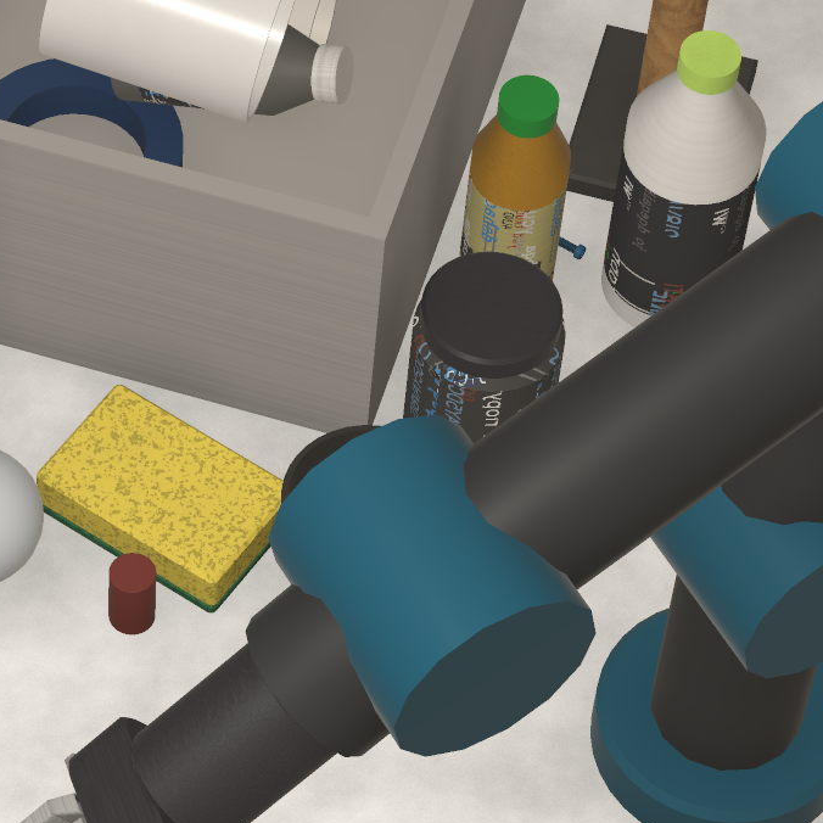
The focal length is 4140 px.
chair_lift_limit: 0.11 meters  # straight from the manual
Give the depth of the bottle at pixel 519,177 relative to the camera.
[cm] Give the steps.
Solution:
Physical span ≈ 4.8 cm
Edge pixels: (470, 167), (566, 181)
Apparent span = √((566 - 470)² + (181 - 167)²) = 97 px
Depth = focal length · physical span / apparent span = 4140 · 4.8 / 97 = 204.9 cm
